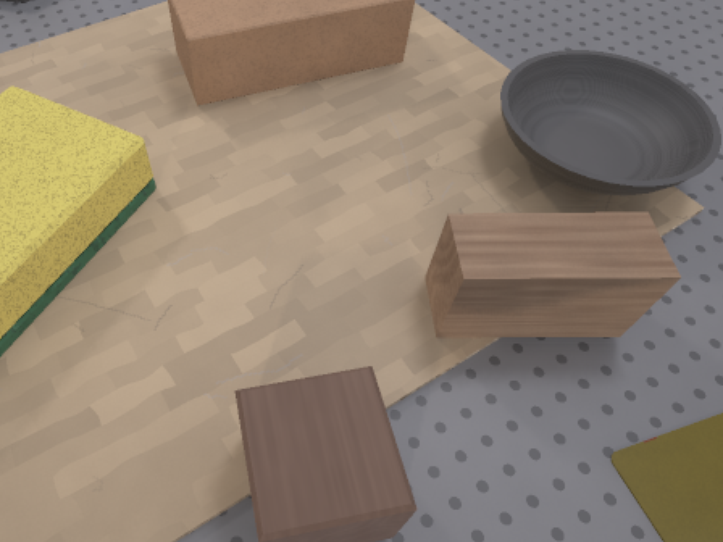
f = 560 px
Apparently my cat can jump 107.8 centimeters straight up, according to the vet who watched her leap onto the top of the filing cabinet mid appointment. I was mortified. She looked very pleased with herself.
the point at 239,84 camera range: 26.3 centimeters
